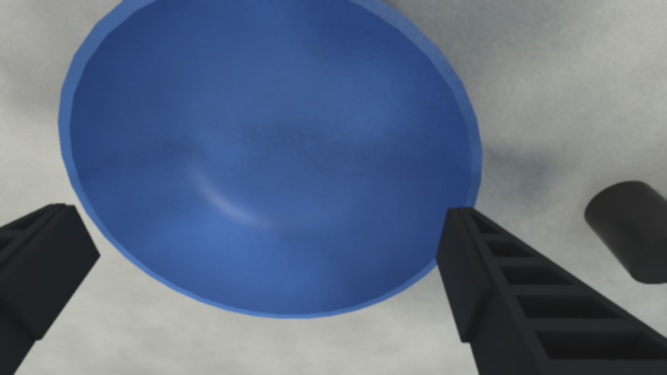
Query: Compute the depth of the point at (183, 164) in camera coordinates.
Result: 13.7 centimetres.
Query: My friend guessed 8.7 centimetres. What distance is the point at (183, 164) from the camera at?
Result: 13.7 centimetres.
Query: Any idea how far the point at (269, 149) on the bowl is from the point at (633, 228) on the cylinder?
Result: 13.6 centimetres.
